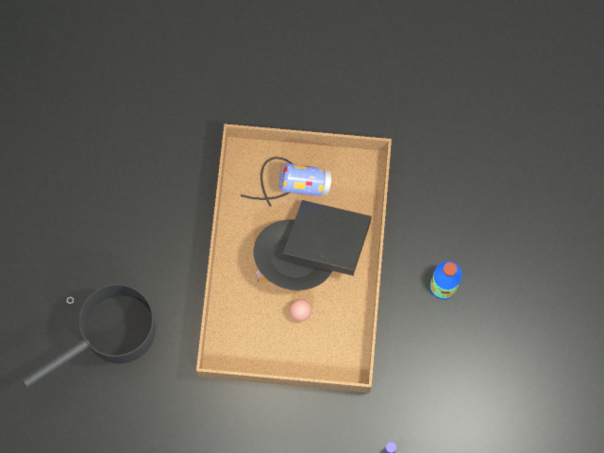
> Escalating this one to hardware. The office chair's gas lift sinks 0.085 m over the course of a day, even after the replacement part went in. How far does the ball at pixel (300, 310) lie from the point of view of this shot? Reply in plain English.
The ball at pixel (300, 310) has a depth from the camera of 3.6 m.
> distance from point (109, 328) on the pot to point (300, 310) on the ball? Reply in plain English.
The 3D distance between point (109, 328) on the pot and point (300, 310) on the ball comes to 0.5 m.
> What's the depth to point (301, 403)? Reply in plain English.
Along the camera's viewing axis, point (301, 403) is 3.6 m out.
